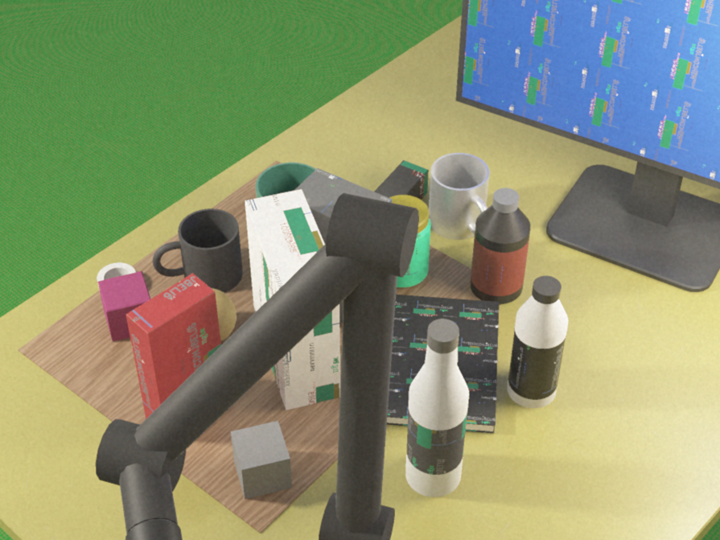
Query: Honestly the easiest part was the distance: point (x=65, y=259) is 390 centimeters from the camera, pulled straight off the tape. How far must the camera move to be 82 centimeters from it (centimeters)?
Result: 308
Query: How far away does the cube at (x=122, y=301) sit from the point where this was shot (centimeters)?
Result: 197
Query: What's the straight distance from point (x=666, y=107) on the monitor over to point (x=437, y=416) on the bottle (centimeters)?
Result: 68.7
